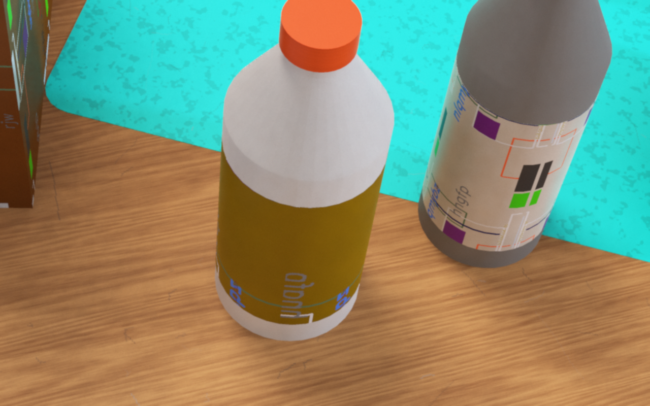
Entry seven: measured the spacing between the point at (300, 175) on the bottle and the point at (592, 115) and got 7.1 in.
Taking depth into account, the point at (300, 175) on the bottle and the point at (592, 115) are 7.1 in apart.
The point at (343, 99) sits 14.4 in from the camera.
